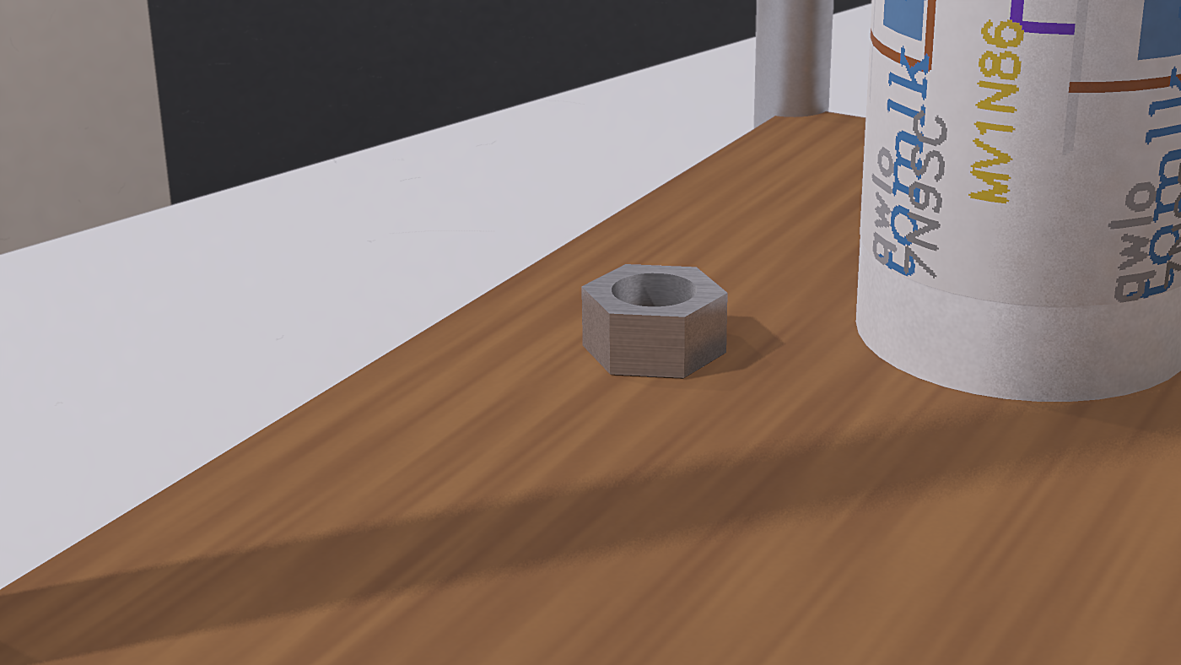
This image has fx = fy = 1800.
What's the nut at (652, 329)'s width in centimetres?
2.2 centimetres

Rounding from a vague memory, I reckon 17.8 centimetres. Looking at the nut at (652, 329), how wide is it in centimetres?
I'd say 2.2 centimetres.

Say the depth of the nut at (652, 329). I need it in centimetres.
26.4 centimetres or so.

